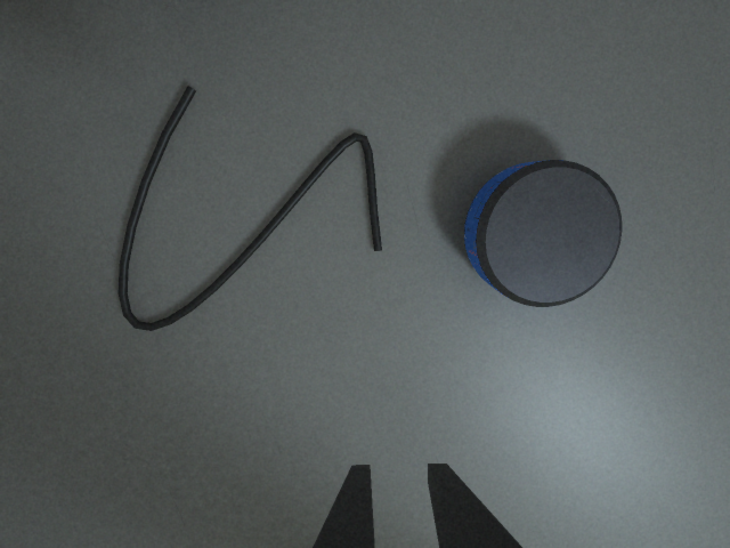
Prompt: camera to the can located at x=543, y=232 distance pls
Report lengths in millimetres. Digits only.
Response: 241

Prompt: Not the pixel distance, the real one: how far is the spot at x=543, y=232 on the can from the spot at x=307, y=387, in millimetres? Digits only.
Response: 181

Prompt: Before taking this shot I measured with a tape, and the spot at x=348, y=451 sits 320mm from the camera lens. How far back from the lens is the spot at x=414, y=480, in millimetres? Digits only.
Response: 327

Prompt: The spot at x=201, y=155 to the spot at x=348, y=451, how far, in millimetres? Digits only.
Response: 232

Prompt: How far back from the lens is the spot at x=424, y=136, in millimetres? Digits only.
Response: 274

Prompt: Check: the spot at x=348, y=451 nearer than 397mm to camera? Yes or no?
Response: Yes.

